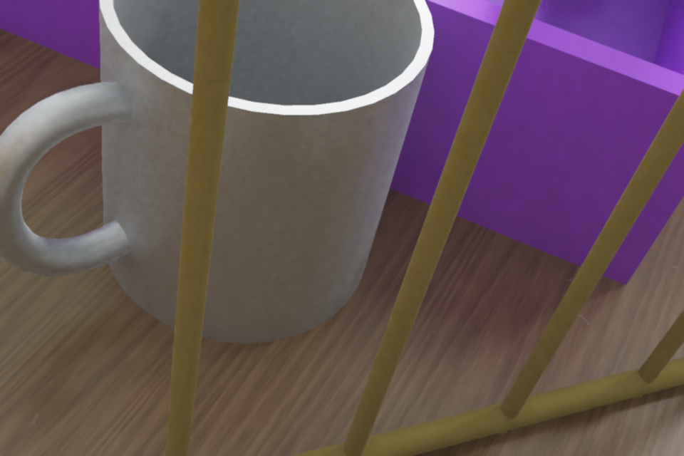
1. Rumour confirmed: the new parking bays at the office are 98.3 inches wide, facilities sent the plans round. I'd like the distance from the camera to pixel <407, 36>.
9.8 inches.
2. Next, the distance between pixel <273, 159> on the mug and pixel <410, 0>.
2.5 inches.
